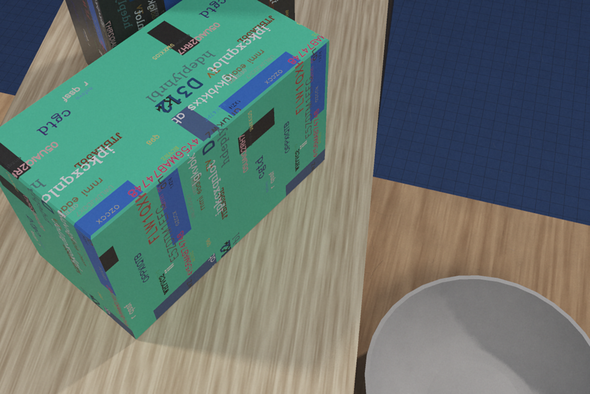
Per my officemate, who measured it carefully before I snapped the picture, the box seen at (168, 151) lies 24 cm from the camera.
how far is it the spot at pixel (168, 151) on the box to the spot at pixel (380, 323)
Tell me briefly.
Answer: It comes to 28 cm.
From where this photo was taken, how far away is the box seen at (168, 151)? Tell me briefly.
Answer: 24 cm from the camera.
